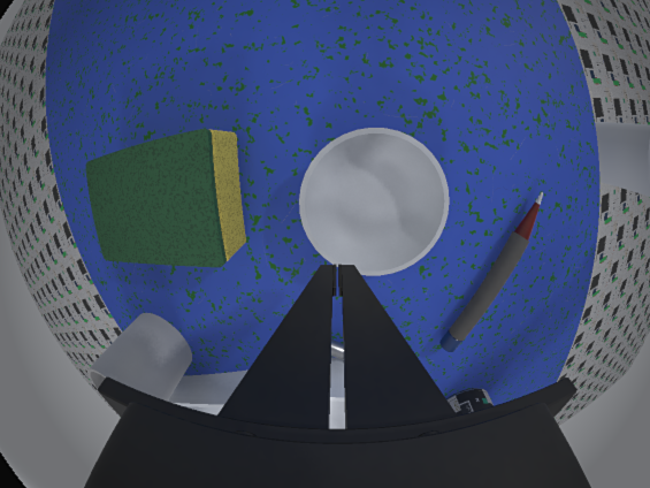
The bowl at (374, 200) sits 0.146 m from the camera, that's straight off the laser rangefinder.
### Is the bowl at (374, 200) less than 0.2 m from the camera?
Yes.

